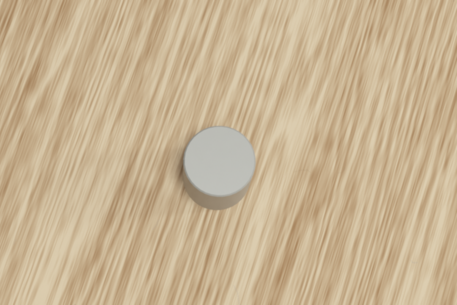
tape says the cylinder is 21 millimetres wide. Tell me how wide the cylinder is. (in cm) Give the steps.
Physical size = 2.1 cm (from the question)
No estimate is needed, so the answer is 2.1 cm.
